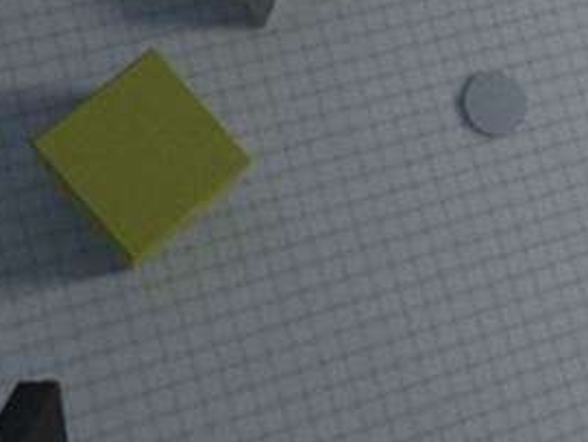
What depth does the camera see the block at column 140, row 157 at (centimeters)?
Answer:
30
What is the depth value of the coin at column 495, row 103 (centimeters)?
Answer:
38
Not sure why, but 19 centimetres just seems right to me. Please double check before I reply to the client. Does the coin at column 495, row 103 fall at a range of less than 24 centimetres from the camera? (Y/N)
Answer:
N.
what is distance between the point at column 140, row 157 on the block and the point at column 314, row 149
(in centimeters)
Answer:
9
